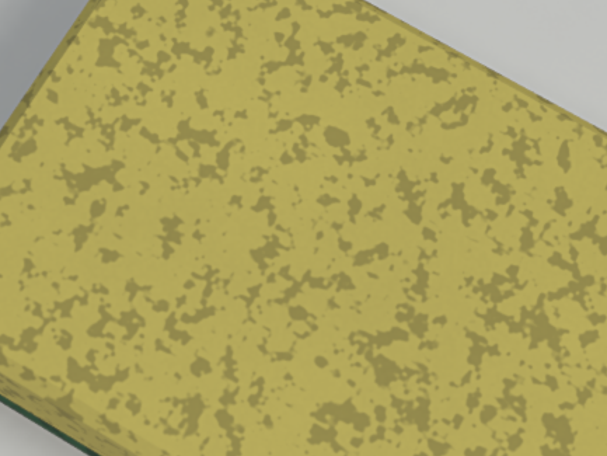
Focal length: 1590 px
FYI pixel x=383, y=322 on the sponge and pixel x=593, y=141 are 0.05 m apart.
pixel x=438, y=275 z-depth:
0.27 m
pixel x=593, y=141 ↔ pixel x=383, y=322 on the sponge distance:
0.05 m
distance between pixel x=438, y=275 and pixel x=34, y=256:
0.07 m
